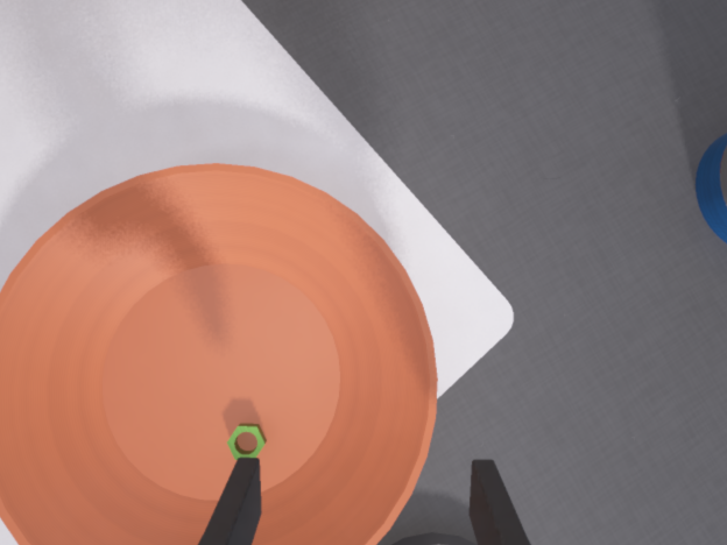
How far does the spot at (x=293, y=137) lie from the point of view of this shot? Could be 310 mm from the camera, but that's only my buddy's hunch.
The spot at (x=293, y=137) sits about 224 mm away.

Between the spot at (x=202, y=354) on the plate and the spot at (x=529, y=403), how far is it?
Roughly 141 mm.

